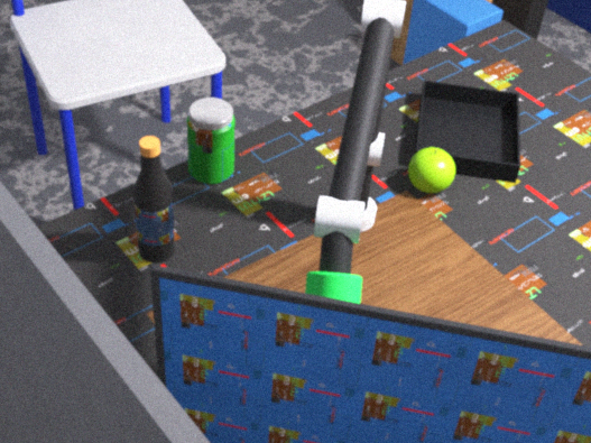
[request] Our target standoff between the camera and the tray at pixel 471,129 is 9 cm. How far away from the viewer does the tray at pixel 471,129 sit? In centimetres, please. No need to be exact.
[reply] 180 cm
